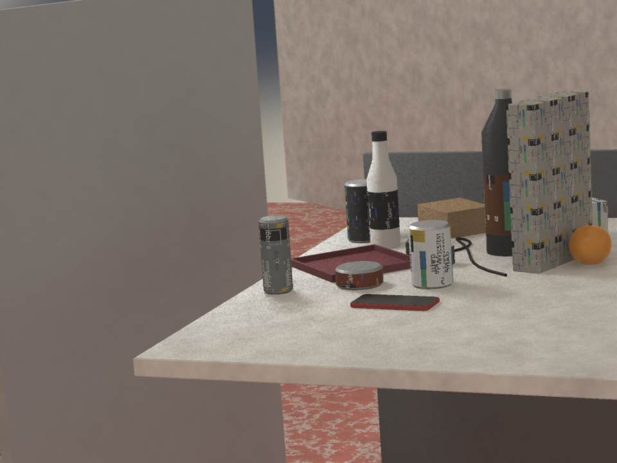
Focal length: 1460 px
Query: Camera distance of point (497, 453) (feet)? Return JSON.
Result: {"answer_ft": 10.9}
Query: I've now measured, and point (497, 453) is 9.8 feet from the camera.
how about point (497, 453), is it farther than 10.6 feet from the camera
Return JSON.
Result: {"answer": false}
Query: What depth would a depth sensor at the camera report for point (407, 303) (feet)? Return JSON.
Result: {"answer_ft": 7.2}
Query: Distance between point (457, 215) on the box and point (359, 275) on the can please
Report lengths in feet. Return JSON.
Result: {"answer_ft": 1.3}
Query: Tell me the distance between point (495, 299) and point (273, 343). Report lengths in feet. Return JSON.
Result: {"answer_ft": 1.2}
